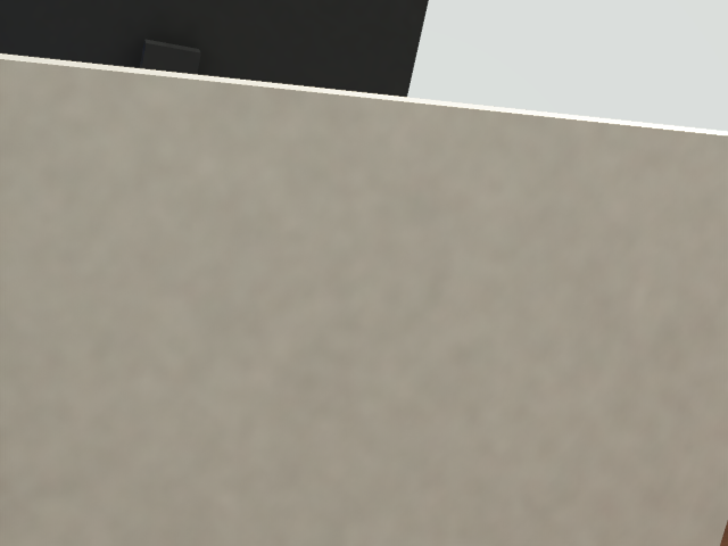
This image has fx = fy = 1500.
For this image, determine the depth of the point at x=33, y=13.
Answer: 1473 millimeters.
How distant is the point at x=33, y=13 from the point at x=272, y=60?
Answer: 242 millimeters.
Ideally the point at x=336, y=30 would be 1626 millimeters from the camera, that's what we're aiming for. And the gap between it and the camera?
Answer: 1536 millimeters.
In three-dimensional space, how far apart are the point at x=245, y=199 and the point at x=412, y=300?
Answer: 202 millimeters.
